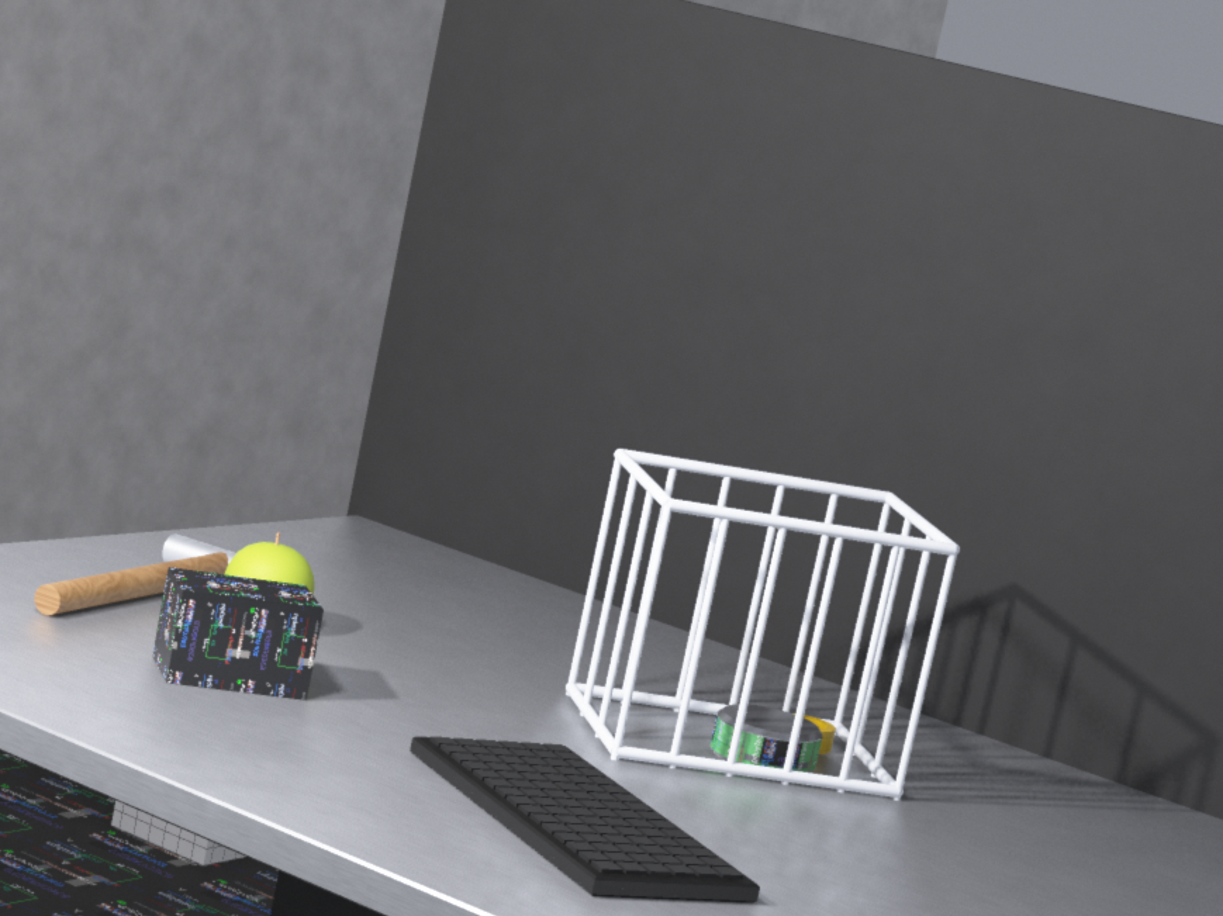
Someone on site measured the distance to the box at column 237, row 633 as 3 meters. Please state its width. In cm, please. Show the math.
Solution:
Depth ~ 300.0 cm (from the question)
Edge pixels: (158, 623), (315, 644)
Size in the image = sqrt((315 - 158)**2 + (644 - 623)**2) = 158 px
Focal length ~ 3540 px
Real size = depth * size in the image / focal length = 300.0 * 158 / 3540 = 13.4 cm
